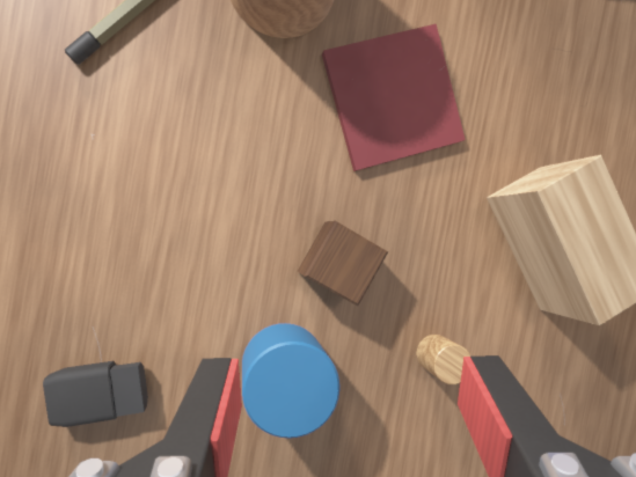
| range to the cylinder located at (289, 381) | 18.8 centimeters |
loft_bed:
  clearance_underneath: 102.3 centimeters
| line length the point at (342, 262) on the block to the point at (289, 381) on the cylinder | 5.4 centimeters |
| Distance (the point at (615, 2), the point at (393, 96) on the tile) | 13.4 centimeters |
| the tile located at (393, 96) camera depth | 22.8 centimeters |
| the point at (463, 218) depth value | 24 centimeters |
